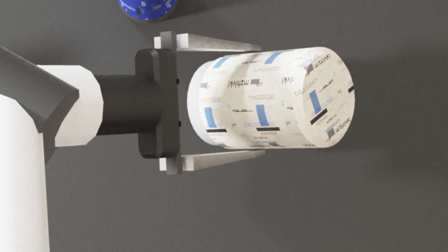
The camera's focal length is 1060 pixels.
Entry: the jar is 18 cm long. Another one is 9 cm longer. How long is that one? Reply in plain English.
That would be 27 cm.
